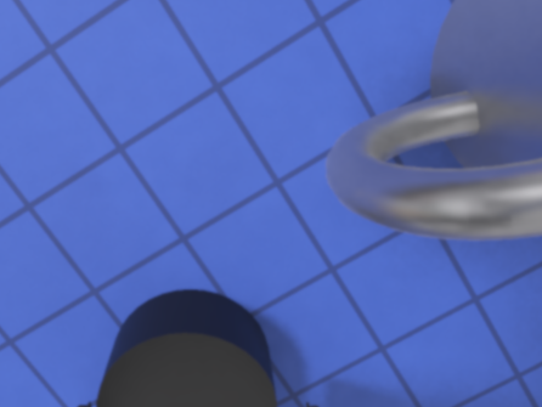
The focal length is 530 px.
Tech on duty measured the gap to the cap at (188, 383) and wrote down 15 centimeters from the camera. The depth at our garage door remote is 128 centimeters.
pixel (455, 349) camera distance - 18 centimeters.
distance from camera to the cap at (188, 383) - 15 centimeters.
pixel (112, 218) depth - 16 centimeters.
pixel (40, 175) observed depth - 15 centimeters.
